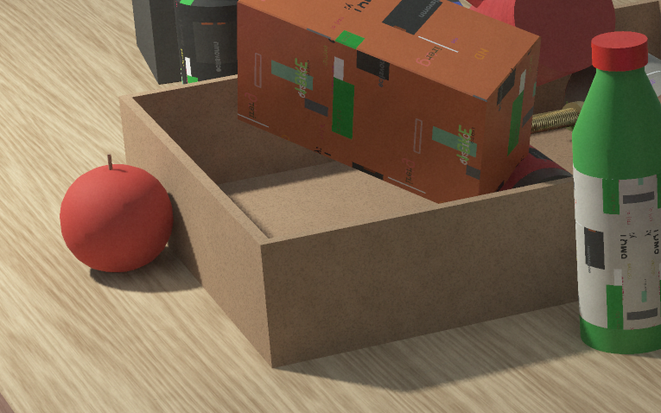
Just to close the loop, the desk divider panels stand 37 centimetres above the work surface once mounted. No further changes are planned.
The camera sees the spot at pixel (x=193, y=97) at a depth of 161 centimetres.
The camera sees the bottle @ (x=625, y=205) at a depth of 131 centimetres.
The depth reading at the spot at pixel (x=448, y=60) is 140 centimetres.
